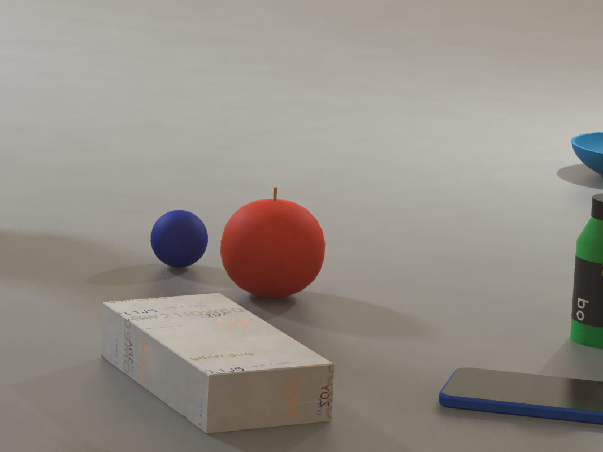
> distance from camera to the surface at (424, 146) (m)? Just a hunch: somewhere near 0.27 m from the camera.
2.56
